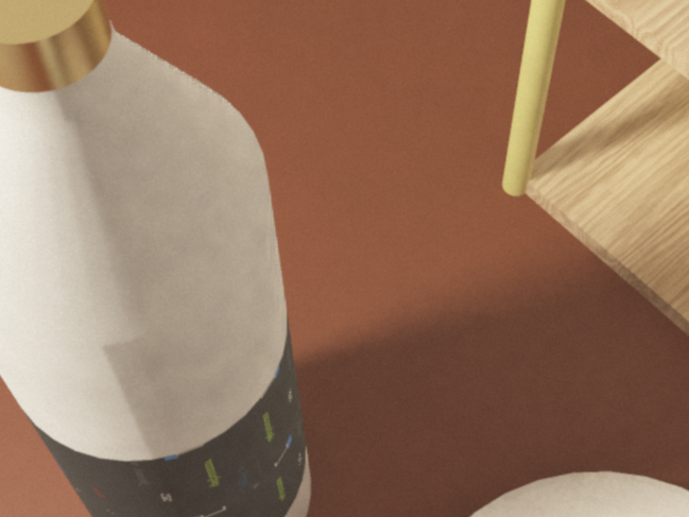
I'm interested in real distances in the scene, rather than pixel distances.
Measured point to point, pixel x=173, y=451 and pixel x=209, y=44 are 12.9 inches apart.
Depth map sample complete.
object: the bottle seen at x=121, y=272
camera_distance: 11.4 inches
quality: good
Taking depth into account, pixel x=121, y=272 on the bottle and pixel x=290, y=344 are 4.7 inches apart.
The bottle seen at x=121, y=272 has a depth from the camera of 11.4 inches.
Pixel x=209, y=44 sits 25.4 inches from the camera.
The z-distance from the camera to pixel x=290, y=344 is 15.8 inches.
